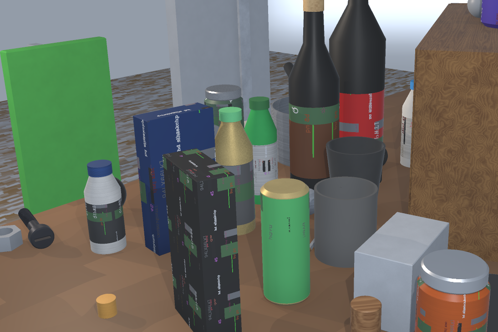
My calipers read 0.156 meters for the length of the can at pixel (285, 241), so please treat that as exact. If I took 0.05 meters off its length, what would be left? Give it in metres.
0.106
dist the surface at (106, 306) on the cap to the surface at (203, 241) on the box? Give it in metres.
0.187
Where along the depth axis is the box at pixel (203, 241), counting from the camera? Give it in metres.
0.692
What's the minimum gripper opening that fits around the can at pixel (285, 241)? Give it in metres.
0.058
